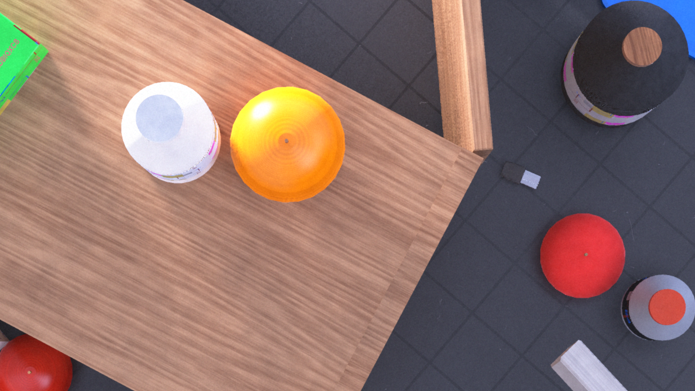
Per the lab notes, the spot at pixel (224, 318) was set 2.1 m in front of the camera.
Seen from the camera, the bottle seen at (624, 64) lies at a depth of 2.4 m.
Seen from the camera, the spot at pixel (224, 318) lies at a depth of 2.1 m.
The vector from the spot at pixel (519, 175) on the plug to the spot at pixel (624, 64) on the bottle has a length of 0.3 m.
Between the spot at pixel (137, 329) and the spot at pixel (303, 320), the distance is 0.1 m.
